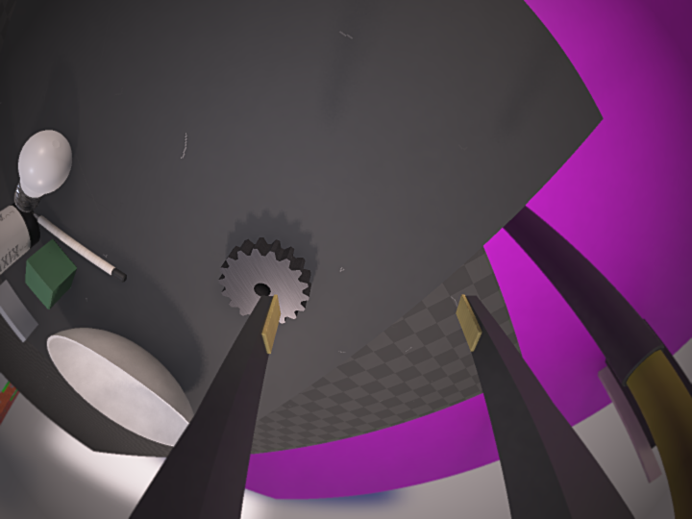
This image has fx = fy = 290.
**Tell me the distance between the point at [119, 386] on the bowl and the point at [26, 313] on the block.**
0.198 m.

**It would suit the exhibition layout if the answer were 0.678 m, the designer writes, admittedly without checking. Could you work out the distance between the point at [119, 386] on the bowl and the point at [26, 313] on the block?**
0.198 m.

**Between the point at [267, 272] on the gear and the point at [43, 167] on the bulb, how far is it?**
0.167 m.

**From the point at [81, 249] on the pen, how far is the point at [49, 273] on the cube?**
0.044 m.

